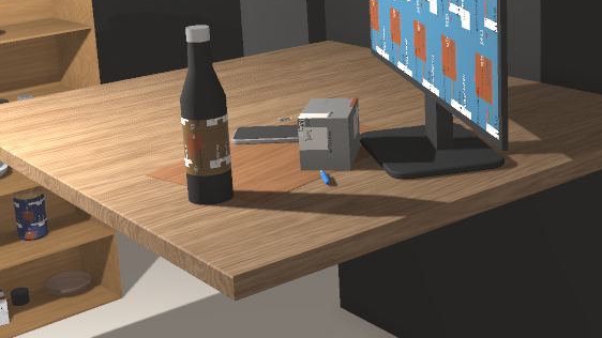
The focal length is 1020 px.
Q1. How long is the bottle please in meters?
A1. Approximately 0.23m.

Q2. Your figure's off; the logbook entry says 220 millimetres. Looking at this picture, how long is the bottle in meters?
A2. It's 0.22m long.

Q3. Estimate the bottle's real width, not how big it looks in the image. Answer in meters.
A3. 0.05m

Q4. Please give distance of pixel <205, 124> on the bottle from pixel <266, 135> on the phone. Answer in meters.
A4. Straight line: 0.29m.

